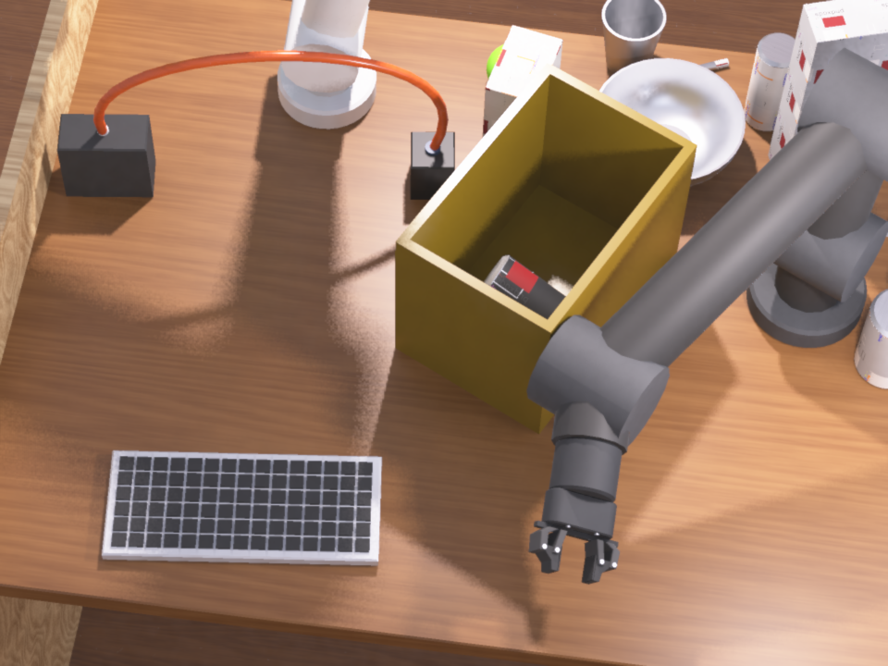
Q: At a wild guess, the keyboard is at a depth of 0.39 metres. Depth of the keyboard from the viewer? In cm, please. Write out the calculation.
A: Real span ≈ 30.0 cm
Endpoints: (107, 504), (379, 511)
Span in the image = √((379 - 107)² + (511 - 504)²) = 272 px
Focal length ≈ 2300 px
Depth = focal length · real span / span in the image = 2300 · 30.0 / 272 = 253.7 cm
